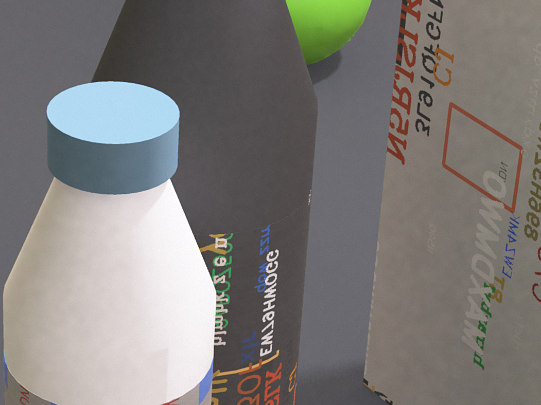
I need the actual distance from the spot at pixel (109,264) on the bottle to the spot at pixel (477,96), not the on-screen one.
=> 14.7 centimetres
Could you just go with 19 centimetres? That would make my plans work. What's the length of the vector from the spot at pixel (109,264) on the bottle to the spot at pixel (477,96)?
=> 14.7 centimetres
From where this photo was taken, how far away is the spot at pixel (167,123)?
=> 42.5 centimetres
